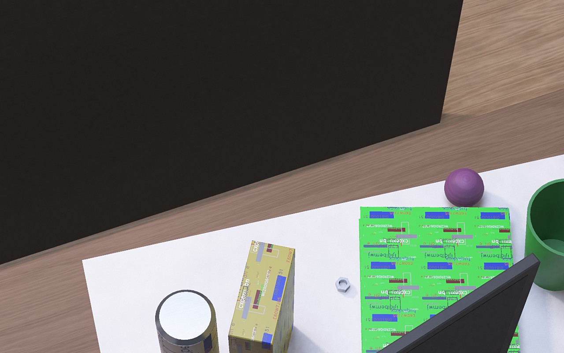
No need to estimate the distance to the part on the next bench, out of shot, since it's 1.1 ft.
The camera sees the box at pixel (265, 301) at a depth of 4 ft.
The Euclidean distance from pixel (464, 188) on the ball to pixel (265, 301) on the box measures 1 ft.
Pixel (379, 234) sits 4.7 ft from the camera.
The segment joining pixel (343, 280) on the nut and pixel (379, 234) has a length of 0.2 ft.
